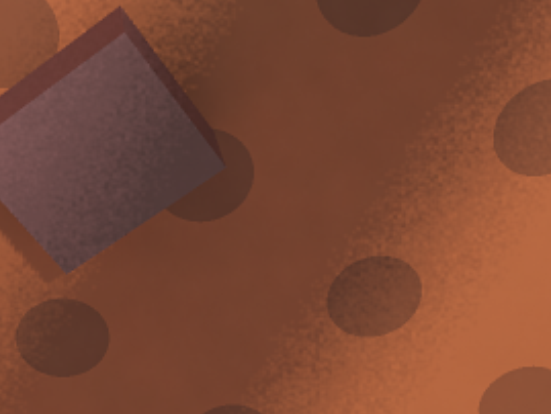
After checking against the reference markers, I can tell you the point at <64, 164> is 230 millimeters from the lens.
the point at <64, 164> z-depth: 230 millimeters
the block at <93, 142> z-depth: 229 millimeters
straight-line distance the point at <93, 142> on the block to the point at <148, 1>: 40 millimeters
